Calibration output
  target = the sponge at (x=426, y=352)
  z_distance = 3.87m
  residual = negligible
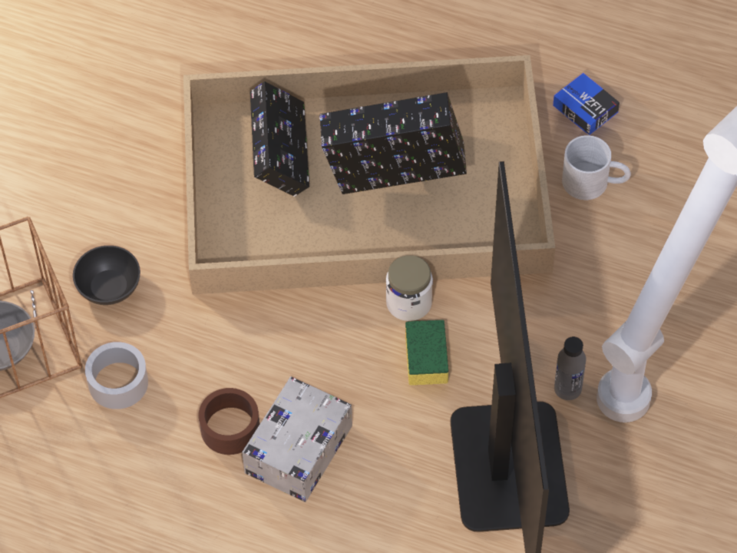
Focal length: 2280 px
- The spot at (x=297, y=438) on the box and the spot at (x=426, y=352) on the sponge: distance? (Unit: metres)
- About 0.28m
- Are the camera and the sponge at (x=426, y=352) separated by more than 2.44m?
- Yes
